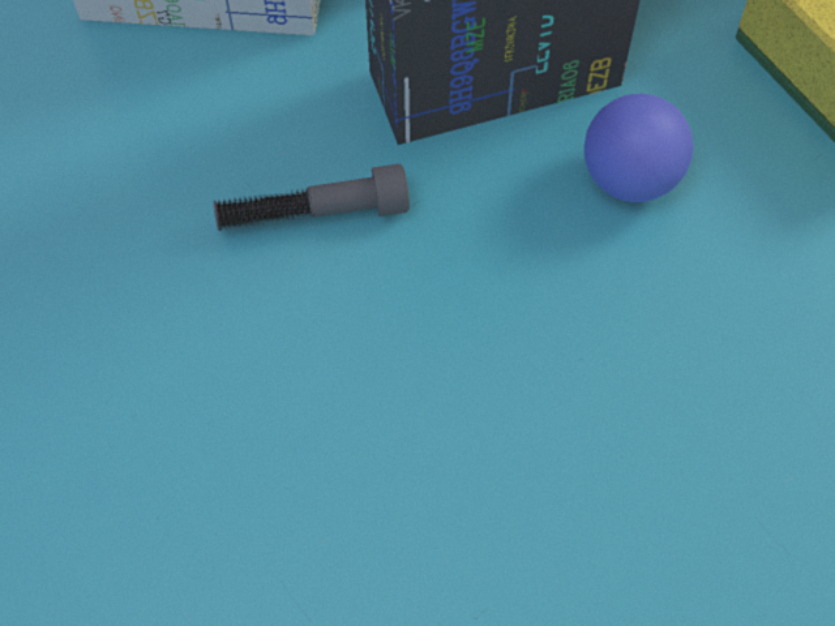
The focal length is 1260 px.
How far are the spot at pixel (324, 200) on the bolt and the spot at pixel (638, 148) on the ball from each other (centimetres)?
11.5 cm
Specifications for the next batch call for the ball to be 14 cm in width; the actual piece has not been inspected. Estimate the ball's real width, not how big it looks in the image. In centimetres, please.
3.9 cm
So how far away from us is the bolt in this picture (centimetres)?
46.2 cm
